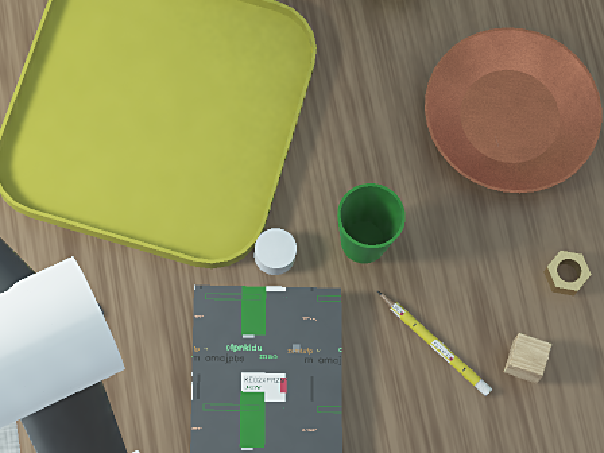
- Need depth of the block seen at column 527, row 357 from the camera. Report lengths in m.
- 1.73 metres
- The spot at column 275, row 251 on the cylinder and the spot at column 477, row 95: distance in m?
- 0.28 metres
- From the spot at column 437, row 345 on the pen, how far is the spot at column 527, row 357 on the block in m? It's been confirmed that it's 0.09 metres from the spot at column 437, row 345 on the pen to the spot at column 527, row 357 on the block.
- 0.09 metres
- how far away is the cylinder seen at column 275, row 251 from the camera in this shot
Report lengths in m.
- 1.75 metres
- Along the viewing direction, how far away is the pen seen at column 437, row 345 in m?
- 1.75 metres
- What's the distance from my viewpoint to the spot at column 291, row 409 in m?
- 1.71 metres
